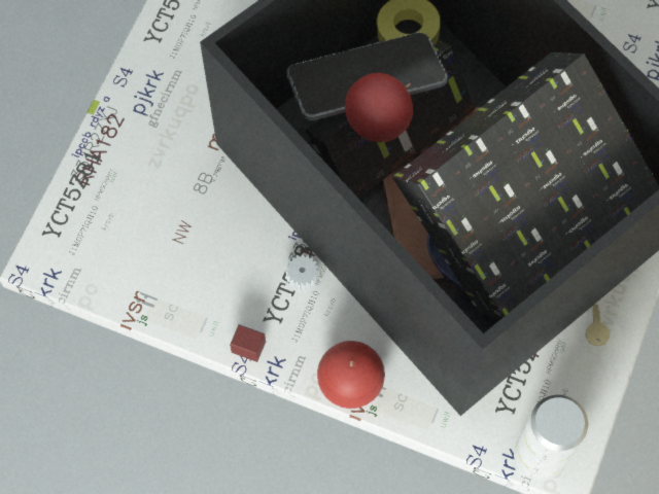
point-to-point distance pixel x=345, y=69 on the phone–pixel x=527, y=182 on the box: 25 cm
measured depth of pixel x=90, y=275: 150 cm
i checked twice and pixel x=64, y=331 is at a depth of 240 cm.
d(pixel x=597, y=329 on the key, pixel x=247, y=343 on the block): 37 cm
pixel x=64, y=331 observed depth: 240 cm
